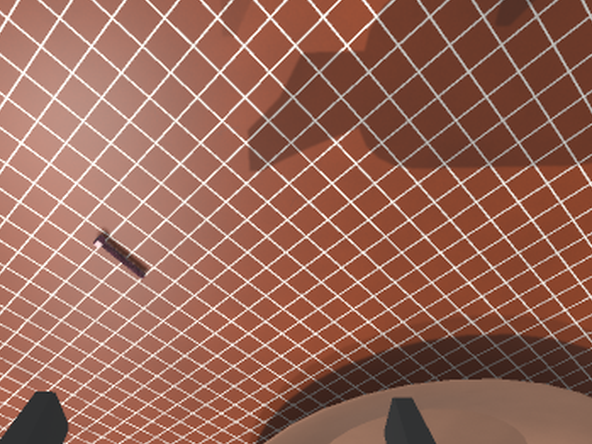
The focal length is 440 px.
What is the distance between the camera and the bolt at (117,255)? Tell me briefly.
I'd say 16.9 centimetres.
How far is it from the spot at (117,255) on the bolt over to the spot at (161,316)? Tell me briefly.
approx 3.9 centimetres
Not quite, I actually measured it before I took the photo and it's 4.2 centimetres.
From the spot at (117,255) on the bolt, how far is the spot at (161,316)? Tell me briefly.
That's given as 4.2 centimetres.
